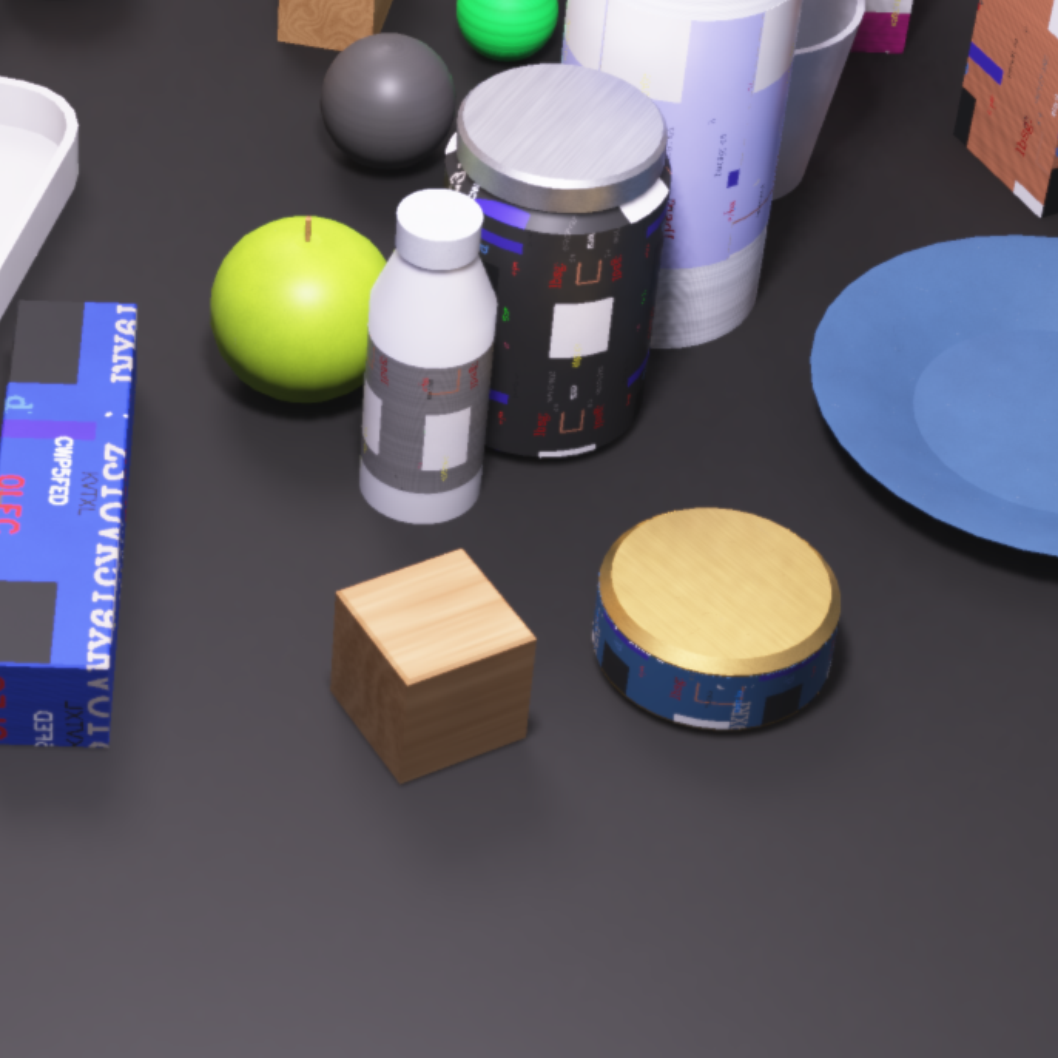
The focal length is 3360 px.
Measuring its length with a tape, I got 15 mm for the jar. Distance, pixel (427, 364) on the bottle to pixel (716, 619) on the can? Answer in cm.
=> about 13.7 centimeters
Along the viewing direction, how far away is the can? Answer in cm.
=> about 116.2 centimeters
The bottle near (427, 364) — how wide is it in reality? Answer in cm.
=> about 4.4 centimeters
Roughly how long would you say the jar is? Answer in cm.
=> That 15 mm doesn't fit this picture. I'd estimate 14.7 centimeters.
